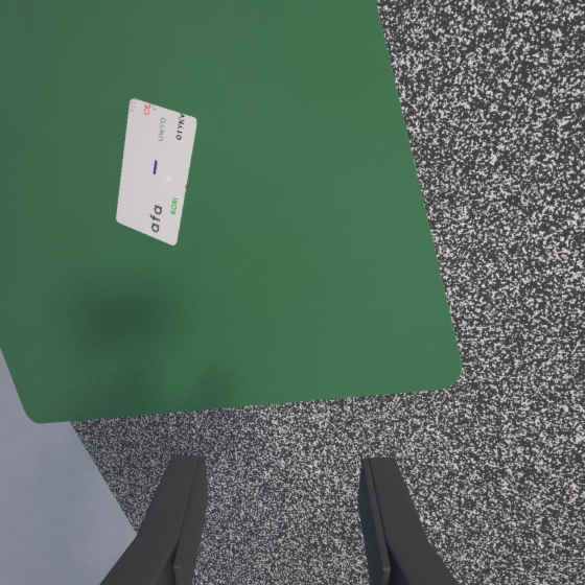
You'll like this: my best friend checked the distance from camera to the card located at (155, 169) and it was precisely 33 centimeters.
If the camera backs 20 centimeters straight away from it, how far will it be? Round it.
53 centimeters
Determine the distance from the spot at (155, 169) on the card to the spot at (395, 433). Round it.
about 24 centimeters
